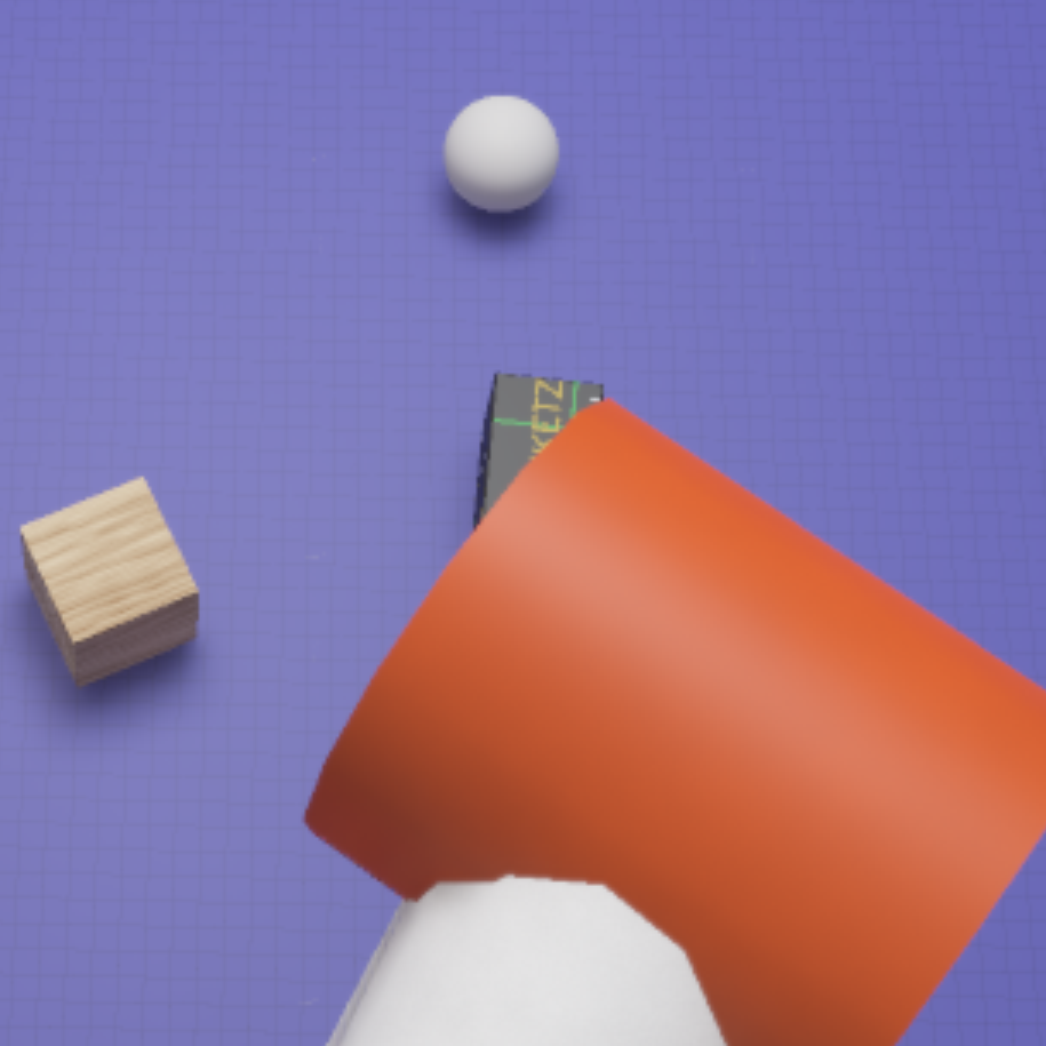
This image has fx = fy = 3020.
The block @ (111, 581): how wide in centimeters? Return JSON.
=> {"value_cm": 4.8}
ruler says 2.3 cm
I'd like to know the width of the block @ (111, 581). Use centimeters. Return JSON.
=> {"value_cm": 2.3}
